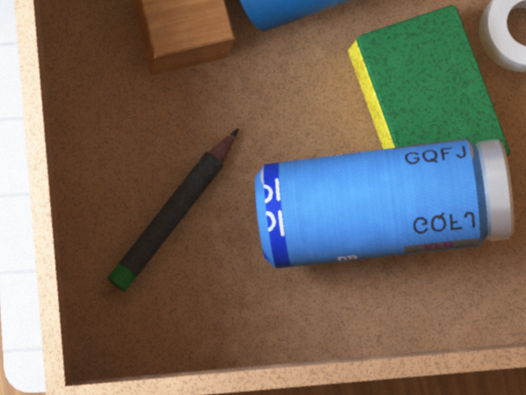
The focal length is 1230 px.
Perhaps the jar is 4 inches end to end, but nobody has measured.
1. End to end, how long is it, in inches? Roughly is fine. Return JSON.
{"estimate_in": 6}
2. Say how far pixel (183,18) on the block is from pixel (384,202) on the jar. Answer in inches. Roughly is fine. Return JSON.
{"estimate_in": 7}
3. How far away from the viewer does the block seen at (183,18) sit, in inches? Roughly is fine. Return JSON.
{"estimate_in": 30}
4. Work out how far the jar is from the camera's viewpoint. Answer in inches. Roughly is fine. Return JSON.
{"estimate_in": 28}
